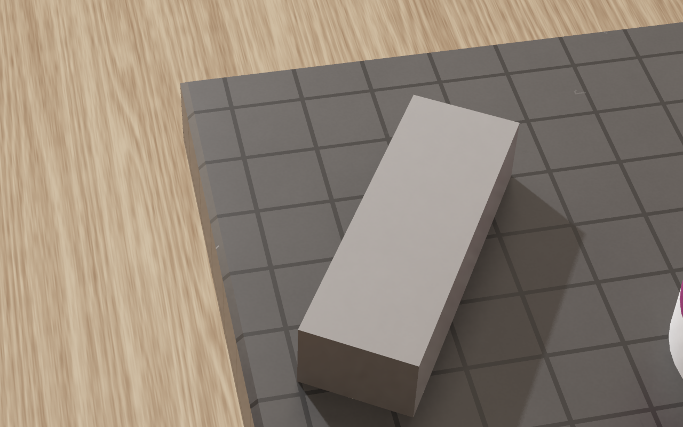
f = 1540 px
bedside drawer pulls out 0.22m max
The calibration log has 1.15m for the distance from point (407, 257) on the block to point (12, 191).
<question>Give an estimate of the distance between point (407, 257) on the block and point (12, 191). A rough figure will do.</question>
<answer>1.15m</answer>
